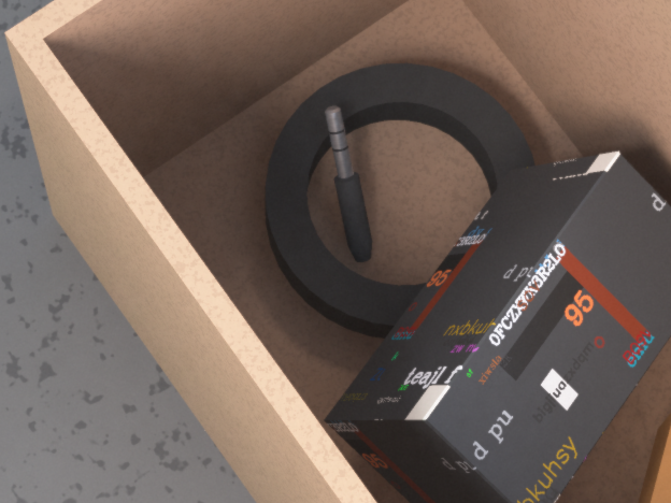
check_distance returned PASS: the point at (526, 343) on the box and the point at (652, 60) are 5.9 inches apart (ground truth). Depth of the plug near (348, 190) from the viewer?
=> 54.7 inches.
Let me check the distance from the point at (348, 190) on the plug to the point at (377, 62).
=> 3.7 inches.
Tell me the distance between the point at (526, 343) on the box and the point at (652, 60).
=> 5.9 inches.
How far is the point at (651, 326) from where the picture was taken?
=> 49.9 inches.
